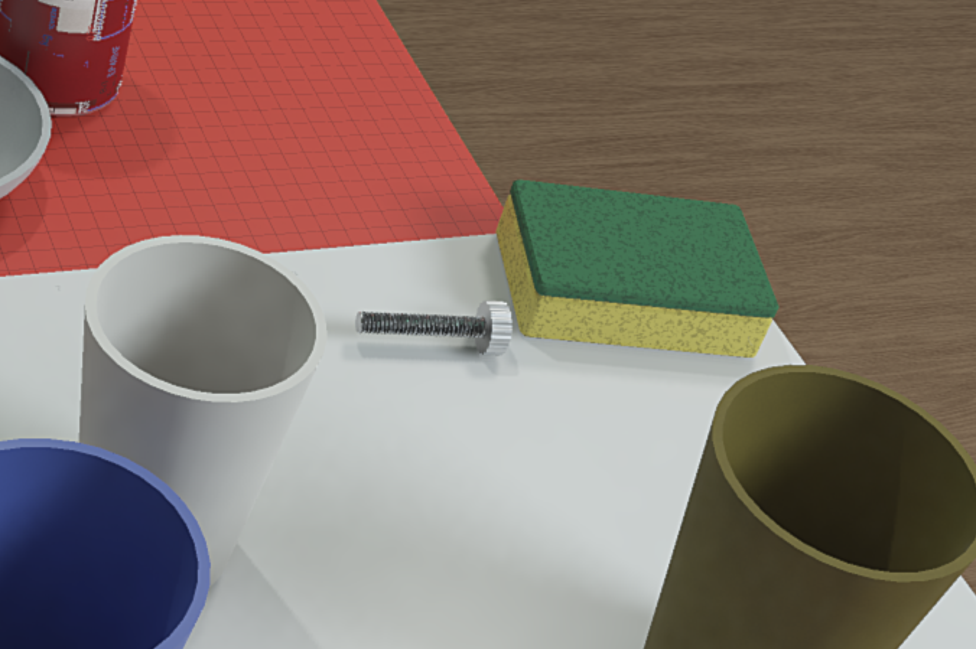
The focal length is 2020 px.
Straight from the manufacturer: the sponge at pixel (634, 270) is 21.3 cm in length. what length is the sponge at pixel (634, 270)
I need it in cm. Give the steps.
Physical span = 21.3 cm (from the question)
No estimate is needed, so the answer is 21.3 cm.
